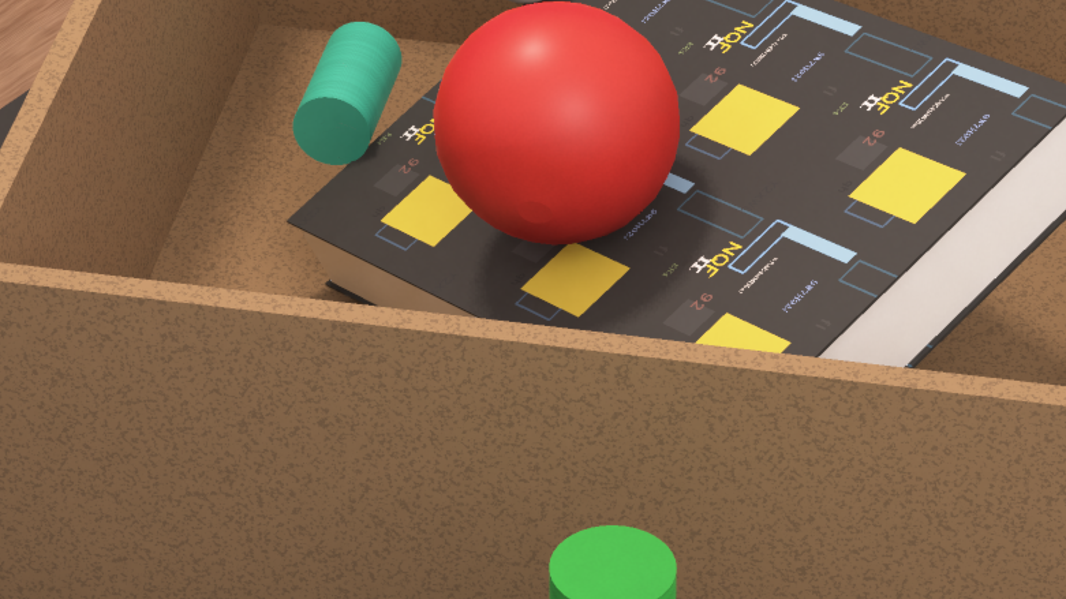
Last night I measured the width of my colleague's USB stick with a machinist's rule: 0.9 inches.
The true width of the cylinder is 0.9 inches.
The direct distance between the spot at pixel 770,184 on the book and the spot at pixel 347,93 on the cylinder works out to 6 inches.
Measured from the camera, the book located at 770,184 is 45.1 inches away.
